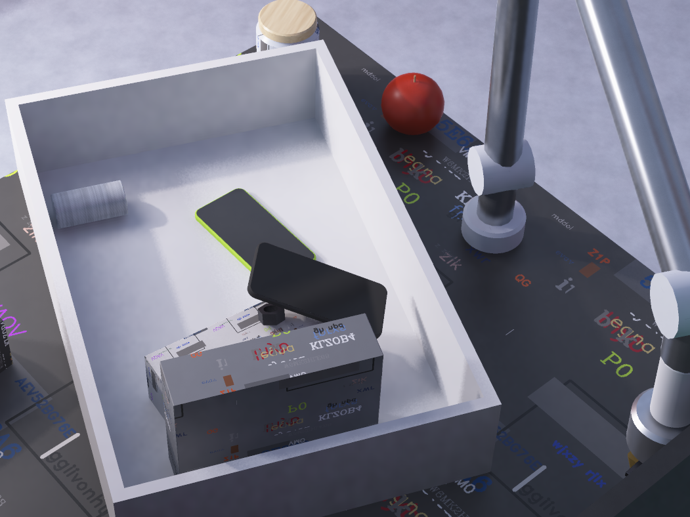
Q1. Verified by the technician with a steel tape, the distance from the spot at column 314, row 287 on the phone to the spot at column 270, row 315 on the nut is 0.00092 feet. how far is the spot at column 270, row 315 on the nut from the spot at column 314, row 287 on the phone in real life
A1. It looks closer to 0.2 feet, so I'd double-check that 0.00092 feet.

